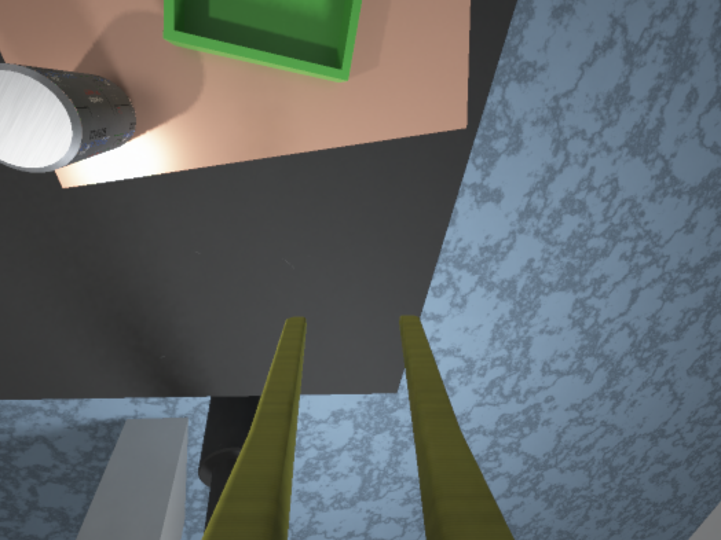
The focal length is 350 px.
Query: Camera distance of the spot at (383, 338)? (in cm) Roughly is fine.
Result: 52 cm.
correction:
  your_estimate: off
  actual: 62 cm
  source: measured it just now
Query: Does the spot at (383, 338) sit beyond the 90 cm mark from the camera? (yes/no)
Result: No.
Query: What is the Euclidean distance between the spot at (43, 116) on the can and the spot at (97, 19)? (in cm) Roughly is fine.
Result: 17 cm.
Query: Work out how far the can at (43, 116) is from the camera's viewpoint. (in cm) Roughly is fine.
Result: 25 cm.
